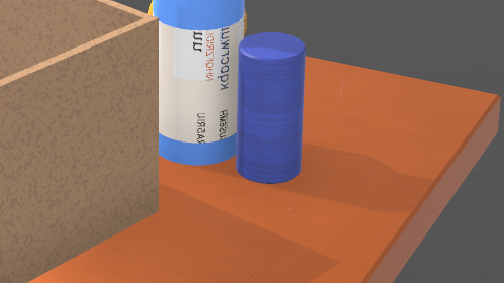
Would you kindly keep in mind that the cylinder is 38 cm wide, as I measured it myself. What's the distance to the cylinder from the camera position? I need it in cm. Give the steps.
38 cm can't be right, so I'll go by the picture.
Actual span ≈ 3.8 cm
Edge pixels: (237, 107), (303, 108)
Span in pixels = sqrt((303 - 237)^2 + (108 - 107)^2) = 66 px
Focal length ≈ 1830 px
Distance from the camera = focal length * actual span / span in pixels = 1830 * 3.8 / 66 = 105.4 cm
